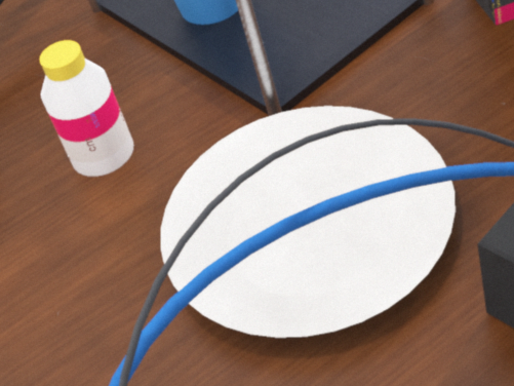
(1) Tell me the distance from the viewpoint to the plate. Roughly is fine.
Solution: 70 centimetres.
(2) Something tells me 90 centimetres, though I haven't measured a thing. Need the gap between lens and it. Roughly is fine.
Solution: 70 centimetres.
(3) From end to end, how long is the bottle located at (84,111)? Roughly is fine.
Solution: 11 centimetres.
